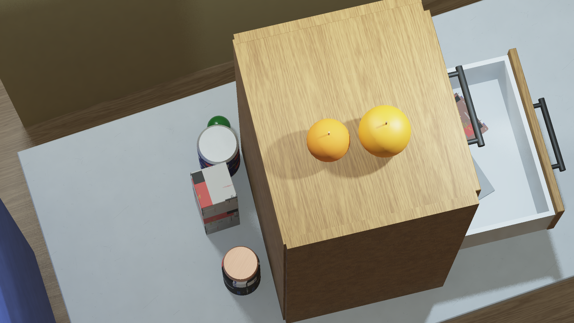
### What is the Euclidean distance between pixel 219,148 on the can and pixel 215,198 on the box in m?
Pixel 219,148 on the can and pixel 215,198 on the box are 0.14 m apart.

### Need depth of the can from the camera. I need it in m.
Relative to the camera, the can sits at a depth of 2.91 m.

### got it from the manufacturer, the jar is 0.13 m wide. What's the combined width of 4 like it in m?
That would be 0.52 m.

